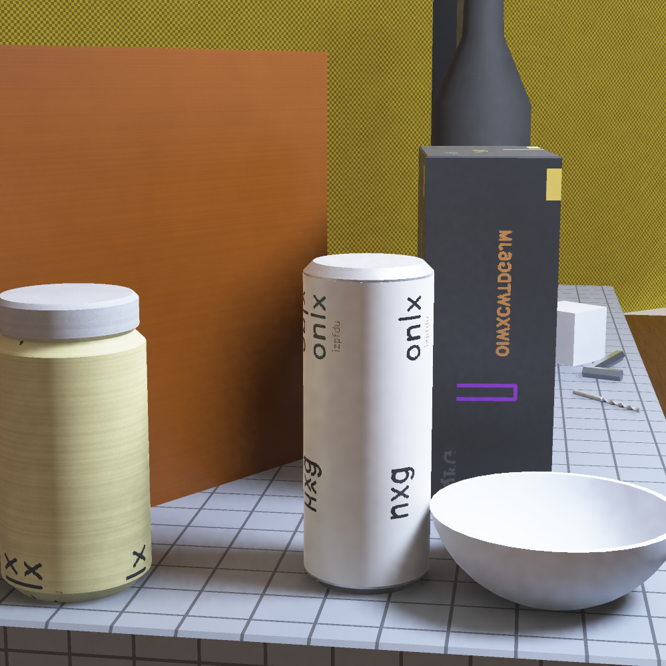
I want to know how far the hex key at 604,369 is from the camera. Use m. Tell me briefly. It's roughly 0.922 m from the lens.
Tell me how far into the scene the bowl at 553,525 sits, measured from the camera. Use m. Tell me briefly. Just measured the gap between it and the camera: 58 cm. The camera is 0.58 m from the bowl at 553,525.
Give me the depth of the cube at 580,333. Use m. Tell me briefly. That's 0.966 m.
